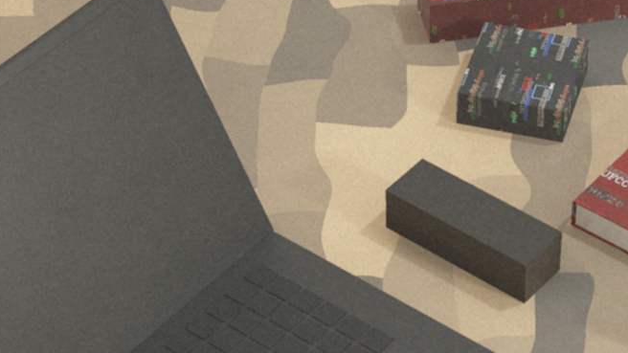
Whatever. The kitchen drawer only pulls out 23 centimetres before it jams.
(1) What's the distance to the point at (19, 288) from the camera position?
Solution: about 132 centimetres
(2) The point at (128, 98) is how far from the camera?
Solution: about 137 centimetres
